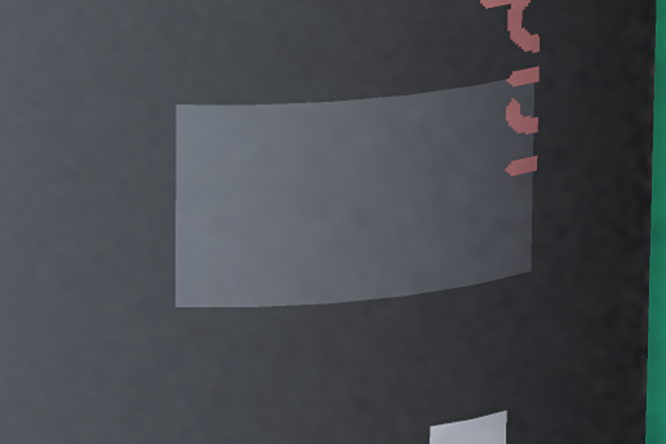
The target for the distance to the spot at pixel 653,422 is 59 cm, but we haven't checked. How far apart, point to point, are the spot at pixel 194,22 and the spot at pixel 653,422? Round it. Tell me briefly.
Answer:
Roughly 14 cm in a straight line.
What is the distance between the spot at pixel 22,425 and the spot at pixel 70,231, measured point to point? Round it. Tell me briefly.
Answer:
About 2 cm.
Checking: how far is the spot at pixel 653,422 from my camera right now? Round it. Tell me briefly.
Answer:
66 cm from the camera.
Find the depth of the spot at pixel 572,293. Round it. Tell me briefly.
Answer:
I'd estimate 56 cm.
